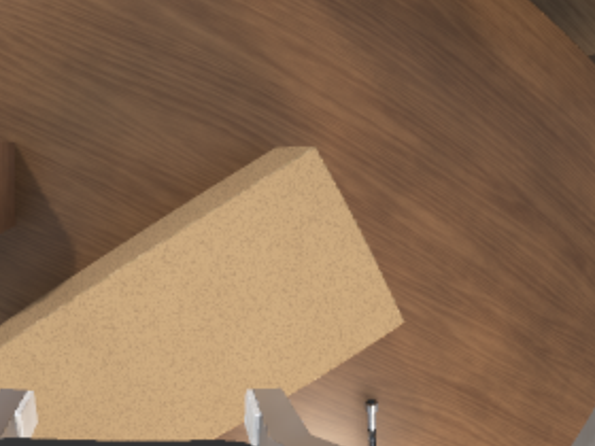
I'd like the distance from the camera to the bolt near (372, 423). 12.9 in
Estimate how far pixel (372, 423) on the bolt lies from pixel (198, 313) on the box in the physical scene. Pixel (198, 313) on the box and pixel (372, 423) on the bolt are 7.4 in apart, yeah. 7.4 in
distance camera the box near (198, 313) 9 in
